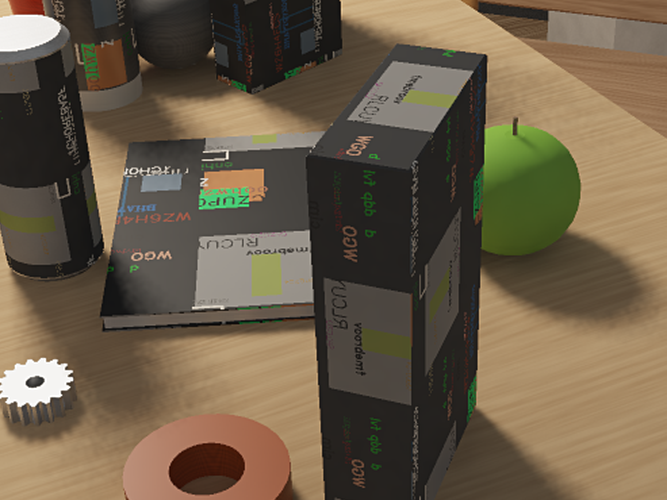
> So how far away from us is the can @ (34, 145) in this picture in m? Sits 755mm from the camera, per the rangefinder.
0.755 m
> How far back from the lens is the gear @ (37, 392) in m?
0.697 m
